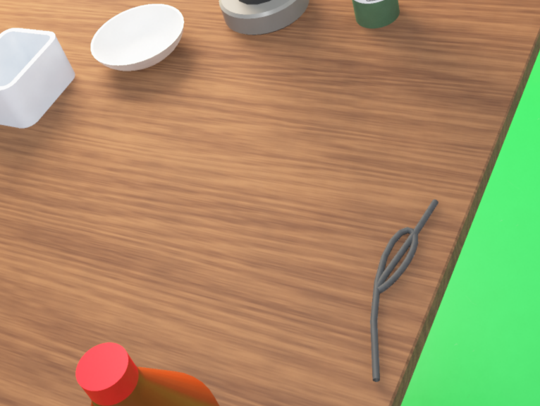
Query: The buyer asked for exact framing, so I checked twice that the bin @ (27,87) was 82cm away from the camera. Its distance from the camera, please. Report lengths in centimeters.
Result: 82 centimetres
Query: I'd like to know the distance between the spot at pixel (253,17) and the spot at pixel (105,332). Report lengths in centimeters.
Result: About 36.3 centimetres
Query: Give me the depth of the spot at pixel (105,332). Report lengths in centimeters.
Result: About 63.4 centimetres
